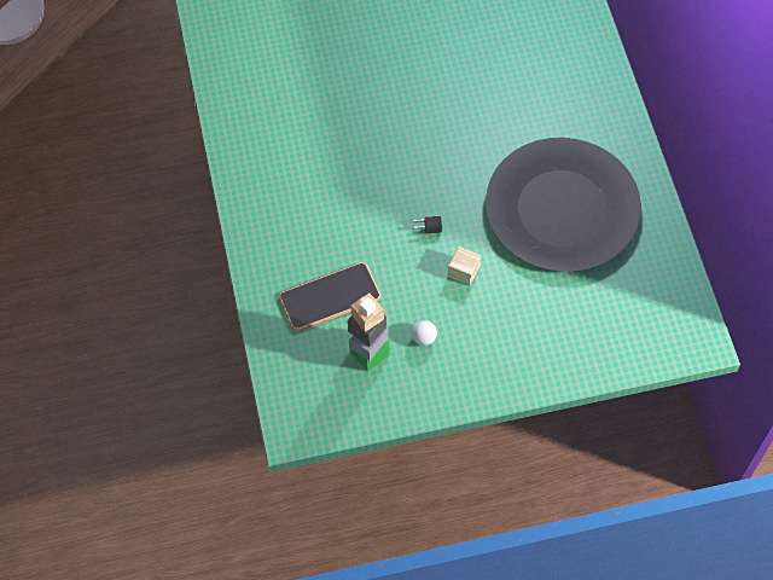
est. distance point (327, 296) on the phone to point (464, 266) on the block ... 0.23 m
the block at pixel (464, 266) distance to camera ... 2.38 m
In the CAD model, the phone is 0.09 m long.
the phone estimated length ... 0.09 m
